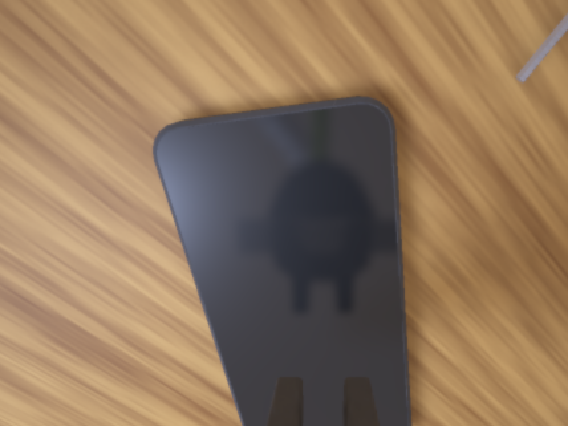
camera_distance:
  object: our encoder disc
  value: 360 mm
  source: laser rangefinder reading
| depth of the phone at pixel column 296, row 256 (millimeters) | 124 |
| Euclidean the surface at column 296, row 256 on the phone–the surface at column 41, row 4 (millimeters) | 104 |
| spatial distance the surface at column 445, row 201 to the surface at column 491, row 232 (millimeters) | 23 |
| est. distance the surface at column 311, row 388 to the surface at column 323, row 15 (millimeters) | 138 |
